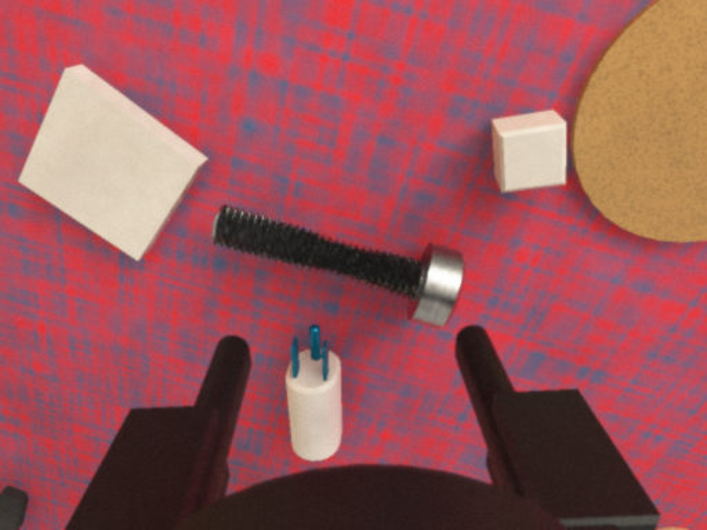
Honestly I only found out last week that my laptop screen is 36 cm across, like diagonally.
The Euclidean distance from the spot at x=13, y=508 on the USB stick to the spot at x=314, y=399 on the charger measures 25 cm.
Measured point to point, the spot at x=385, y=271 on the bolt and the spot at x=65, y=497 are 27.8 cm apart.
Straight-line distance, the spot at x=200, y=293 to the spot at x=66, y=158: 7.4 cm.
